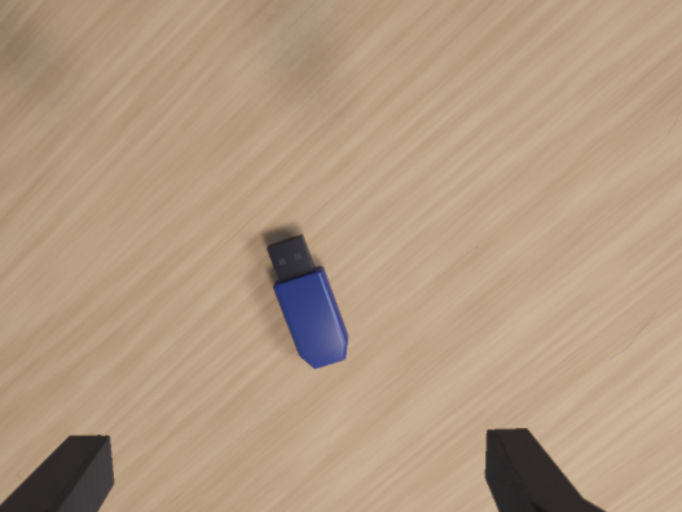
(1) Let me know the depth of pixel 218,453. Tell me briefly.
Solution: Around 243 millimetres.
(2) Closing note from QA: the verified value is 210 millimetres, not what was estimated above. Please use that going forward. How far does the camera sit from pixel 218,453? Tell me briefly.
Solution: Depth: 210 millimetres.
